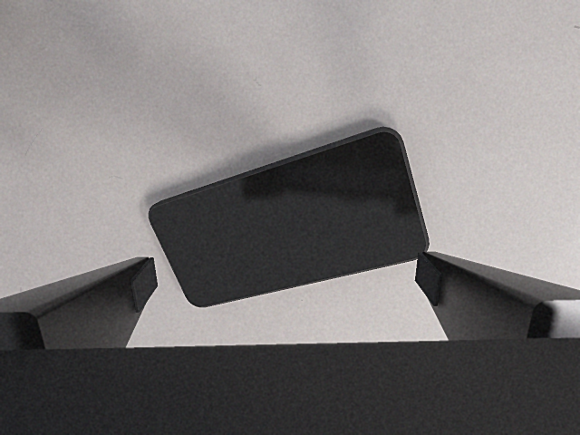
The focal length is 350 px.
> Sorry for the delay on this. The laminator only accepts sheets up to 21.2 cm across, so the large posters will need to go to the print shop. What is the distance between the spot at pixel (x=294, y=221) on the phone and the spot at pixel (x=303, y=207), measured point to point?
0.9 cm
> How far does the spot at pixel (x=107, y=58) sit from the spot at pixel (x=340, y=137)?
13.2 cm
